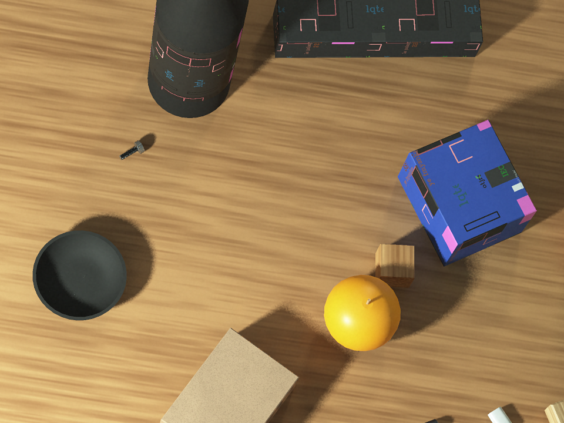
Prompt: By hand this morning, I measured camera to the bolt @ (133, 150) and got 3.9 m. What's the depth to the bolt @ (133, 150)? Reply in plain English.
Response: That's given as 3.9 m.

